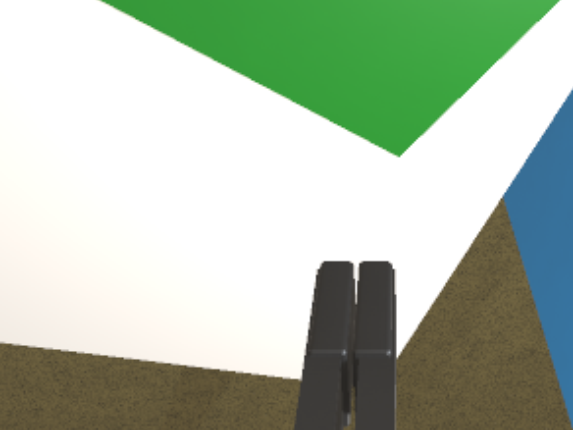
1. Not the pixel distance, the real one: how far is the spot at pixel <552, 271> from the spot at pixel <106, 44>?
Close to 692mm.
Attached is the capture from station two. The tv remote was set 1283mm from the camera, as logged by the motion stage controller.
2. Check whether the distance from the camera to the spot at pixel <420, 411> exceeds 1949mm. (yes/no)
yes
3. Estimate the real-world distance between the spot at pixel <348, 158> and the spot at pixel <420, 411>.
Just about 2059mm.
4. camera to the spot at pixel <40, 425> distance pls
2550mm, roughly.
